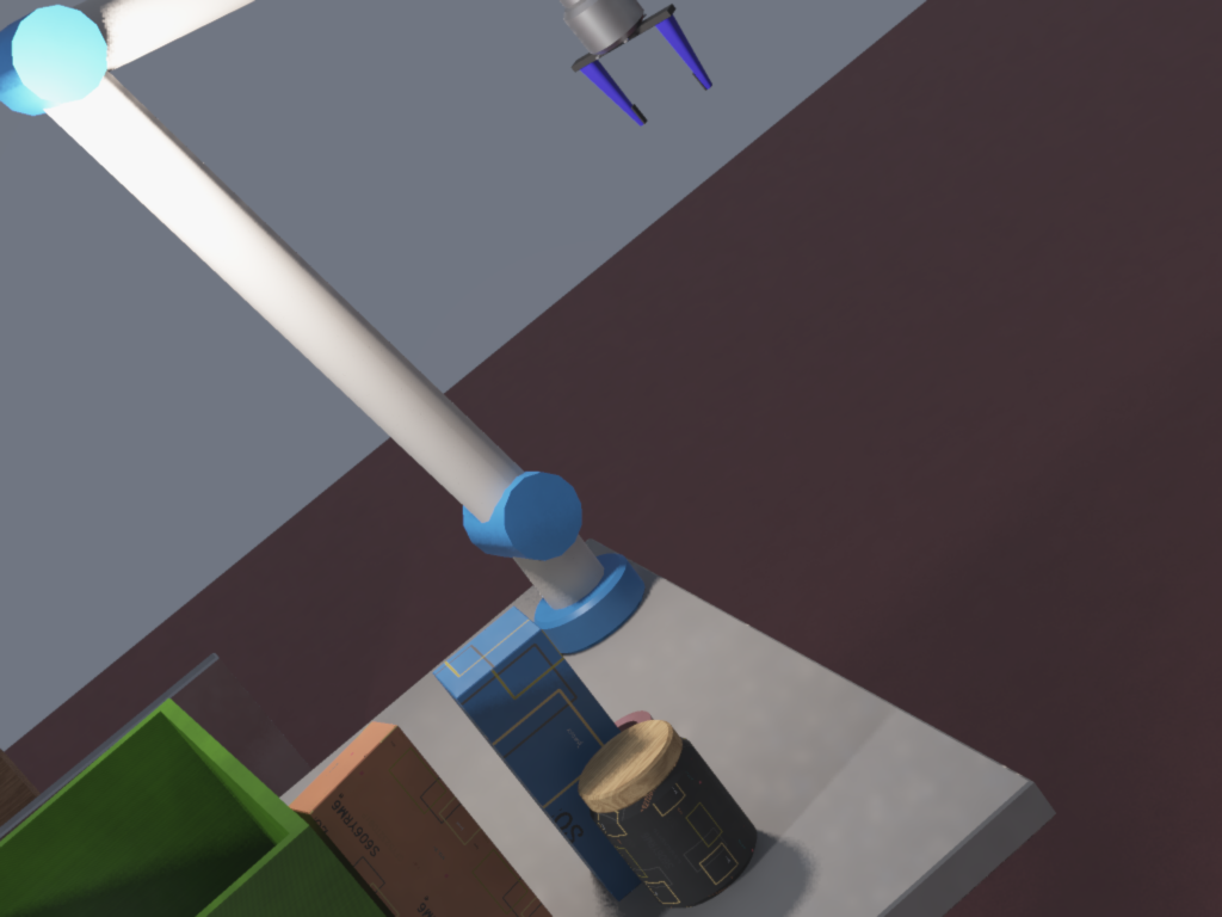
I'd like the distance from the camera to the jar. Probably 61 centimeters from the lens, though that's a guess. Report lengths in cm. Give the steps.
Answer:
Real span ≈ 12.0 cm
Opposite edges: (611, 741), (724, 888)
Span in pixels = √((724 − 611)² + (888 − 741)²) = 185 px
Focal length ≈ 2510 px
Depth = focal length × real span / span in pixels = 2510 × 12.0 / 185 = 162.8 cm
